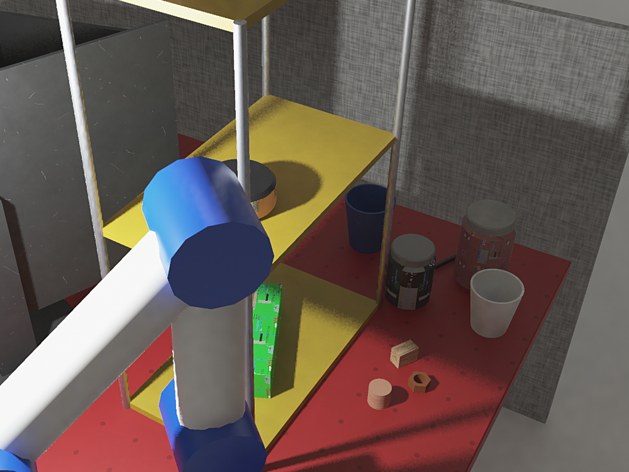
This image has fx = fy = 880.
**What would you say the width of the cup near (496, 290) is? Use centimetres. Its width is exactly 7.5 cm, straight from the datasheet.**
7.5 cm

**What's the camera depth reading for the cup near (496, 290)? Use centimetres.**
146.2 cm

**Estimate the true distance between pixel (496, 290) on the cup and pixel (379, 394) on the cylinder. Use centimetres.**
29.9 cm

